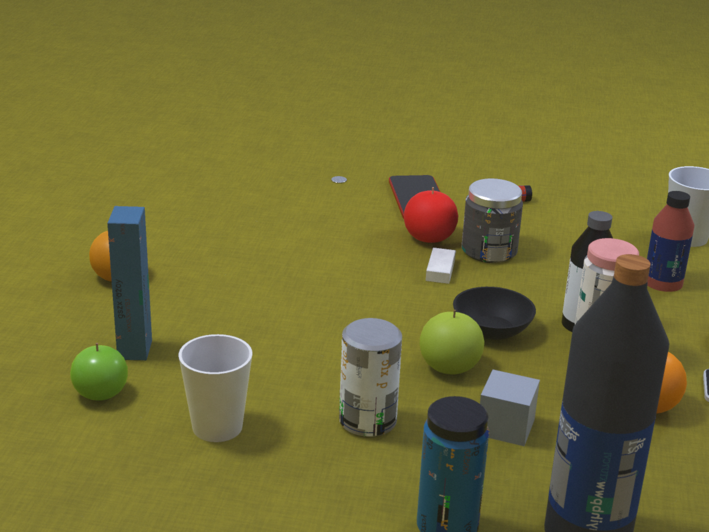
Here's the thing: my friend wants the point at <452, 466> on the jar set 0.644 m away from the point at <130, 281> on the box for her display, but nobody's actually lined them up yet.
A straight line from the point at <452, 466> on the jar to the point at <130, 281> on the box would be 0.483 m long.
